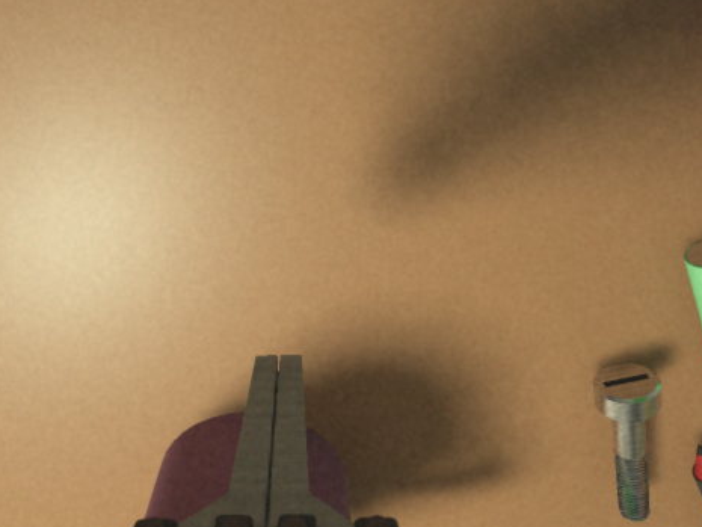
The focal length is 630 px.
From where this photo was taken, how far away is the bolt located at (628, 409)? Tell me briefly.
It's 23.1 cm away.
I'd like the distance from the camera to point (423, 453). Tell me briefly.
26.8 cm.
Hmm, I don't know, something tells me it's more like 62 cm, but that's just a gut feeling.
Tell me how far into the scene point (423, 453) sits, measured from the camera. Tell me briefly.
Maybe 26.8 cm.
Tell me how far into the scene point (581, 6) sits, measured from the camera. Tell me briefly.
The depth is 19 cm.
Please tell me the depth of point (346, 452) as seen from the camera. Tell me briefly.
Roughly 26.6 cm from the viewpoint.
